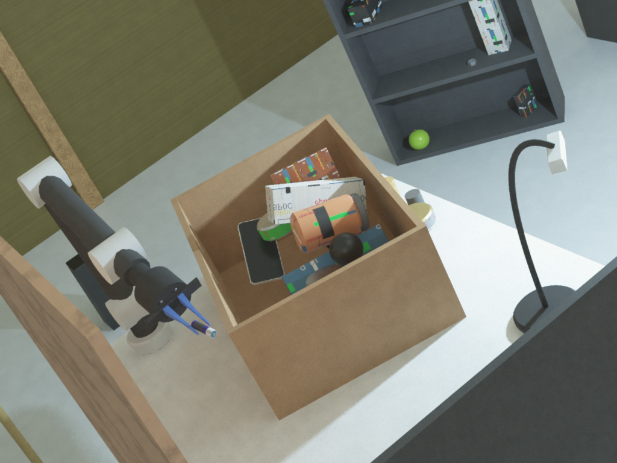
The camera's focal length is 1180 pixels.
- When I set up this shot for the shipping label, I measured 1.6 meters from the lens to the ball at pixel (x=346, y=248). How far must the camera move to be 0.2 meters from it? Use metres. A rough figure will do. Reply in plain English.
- That comes to 1.4 meters.
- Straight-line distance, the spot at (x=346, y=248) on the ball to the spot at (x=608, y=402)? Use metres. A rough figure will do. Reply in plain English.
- Straight line: 0.4 meters.
